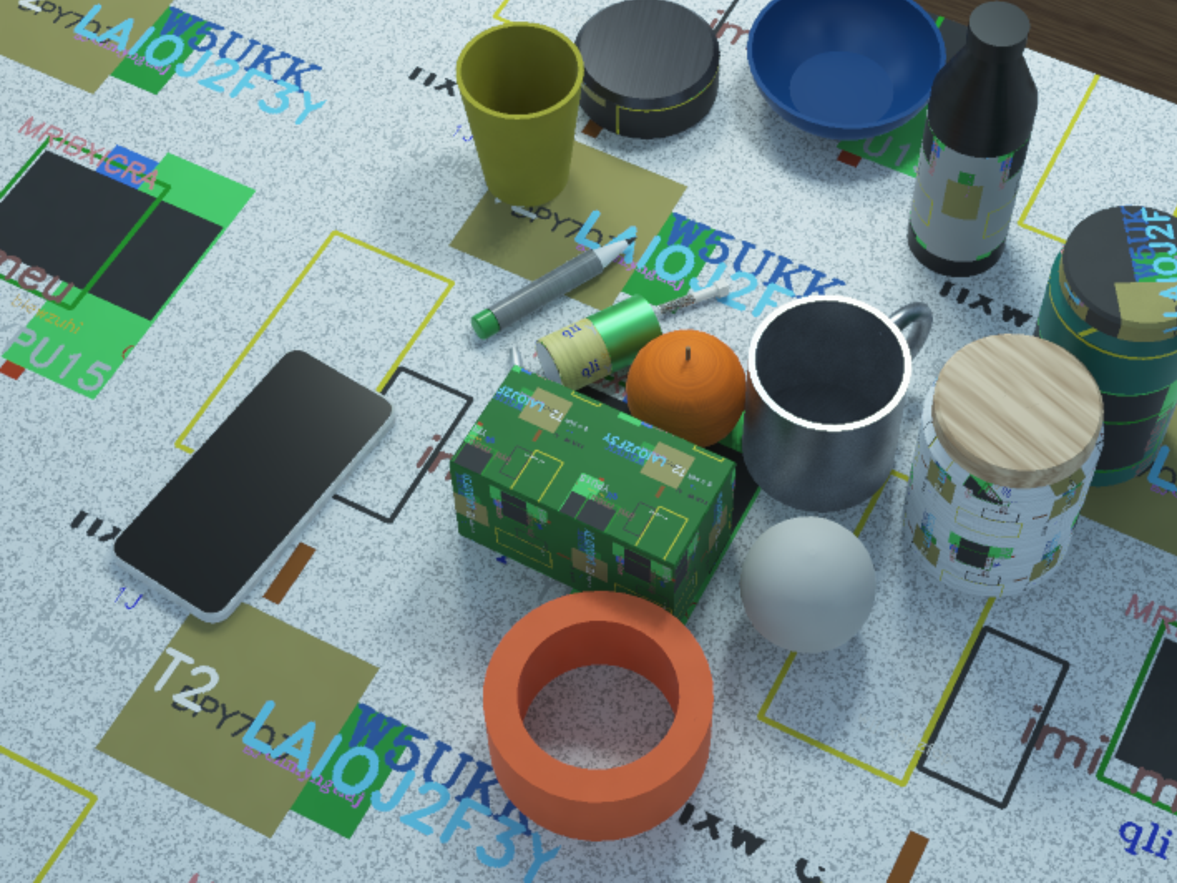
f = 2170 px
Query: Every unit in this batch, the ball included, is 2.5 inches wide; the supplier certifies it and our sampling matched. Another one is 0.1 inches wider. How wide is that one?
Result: It works out to 2.6 inches.
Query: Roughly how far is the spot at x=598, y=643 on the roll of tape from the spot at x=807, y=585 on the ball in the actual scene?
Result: I get 4.2 inches.
